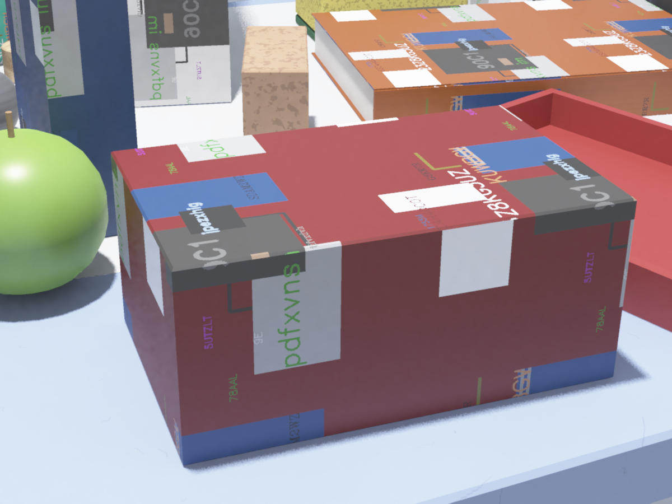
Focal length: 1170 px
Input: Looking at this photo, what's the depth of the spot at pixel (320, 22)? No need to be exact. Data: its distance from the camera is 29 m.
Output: That 29 m doesn't fit this picture. I'd estimate 29 inches.
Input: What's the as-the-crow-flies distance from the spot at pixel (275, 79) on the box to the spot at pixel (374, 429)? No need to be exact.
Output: 9 inches
